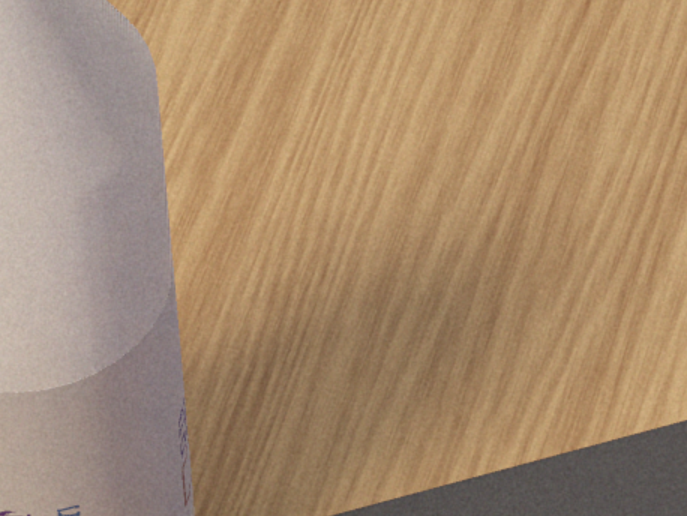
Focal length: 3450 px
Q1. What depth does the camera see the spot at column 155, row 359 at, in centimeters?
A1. 99.9

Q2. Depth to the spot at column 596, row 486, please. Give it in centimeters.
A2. 112.4

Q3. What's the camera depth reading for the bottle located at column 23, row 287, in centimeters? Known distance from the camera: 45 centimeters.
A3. 45

